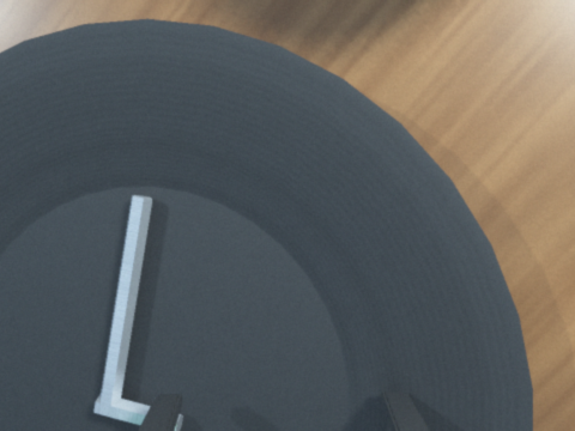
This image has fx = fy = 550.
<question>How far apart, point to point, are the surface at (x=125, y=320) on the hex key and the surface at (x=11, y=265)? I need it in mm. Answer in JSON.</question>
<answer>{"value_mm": 49}</answer>
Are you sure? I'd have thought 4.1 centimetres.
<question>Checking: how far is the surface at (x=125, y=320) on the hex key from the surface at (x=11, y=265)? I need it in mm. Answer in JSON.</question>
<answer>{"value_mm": 49}</answer>
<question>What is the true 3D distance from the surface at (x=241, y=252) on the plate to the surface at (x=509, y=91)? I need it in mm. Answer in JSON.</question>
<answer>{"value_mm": 96}</answer>
